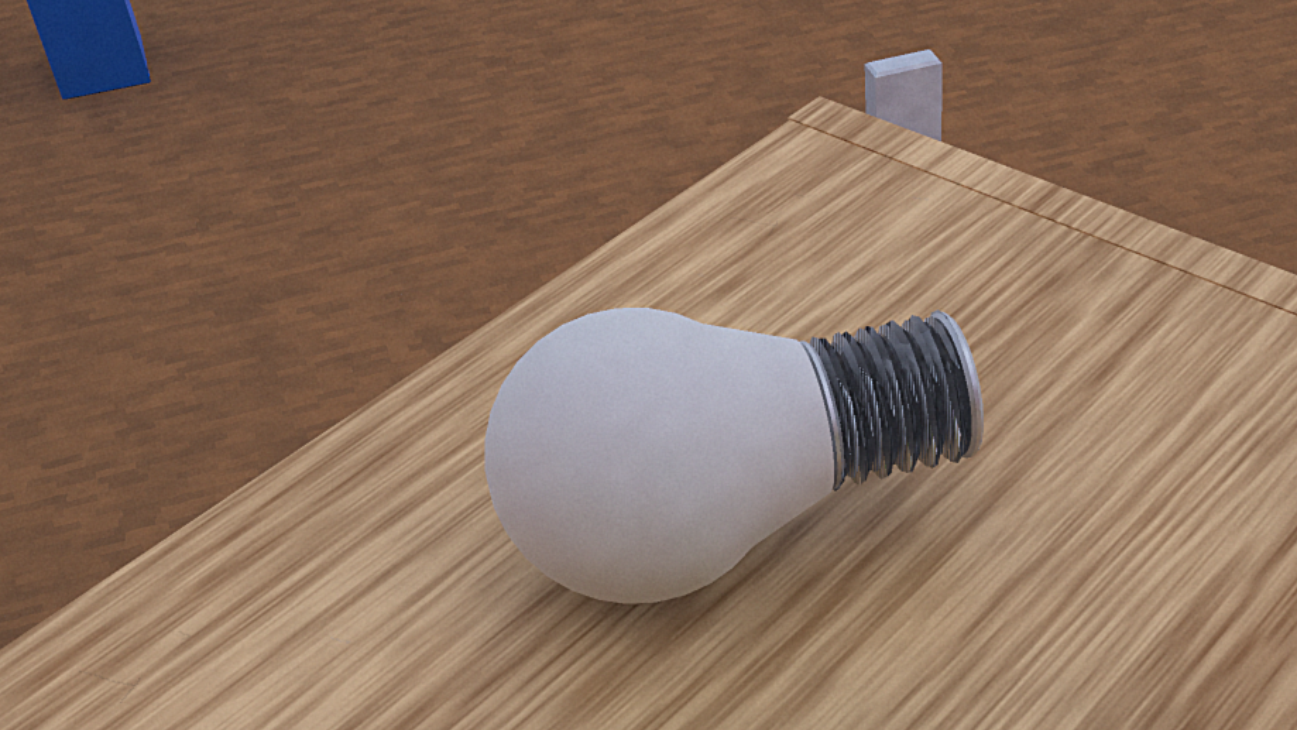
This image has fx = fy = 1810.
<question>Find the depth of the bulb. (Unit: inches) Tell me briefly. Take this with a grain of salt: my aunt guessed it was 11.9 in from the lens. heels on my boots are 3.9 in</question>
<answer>I'd estimate 10.7 in.</answer>
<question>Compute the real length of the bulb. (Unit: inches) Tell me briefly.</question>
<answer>Approximately 3.2 in.</answer>
